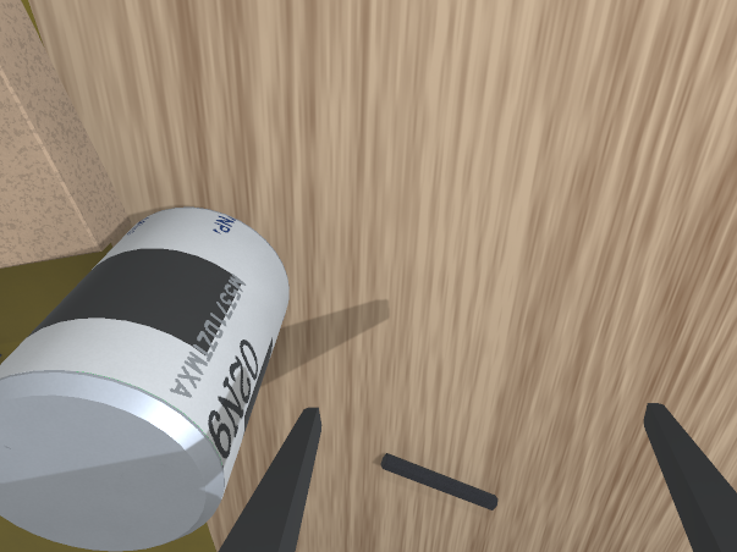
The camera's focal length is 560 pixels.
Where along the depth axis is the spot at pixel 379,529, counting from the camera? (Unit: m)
~0.35 m
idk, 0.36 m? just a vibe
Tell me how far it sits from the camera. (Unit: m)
~0.35 m
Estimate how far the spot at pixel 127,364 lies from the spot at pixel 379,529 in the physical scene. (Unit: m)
~0.24 m
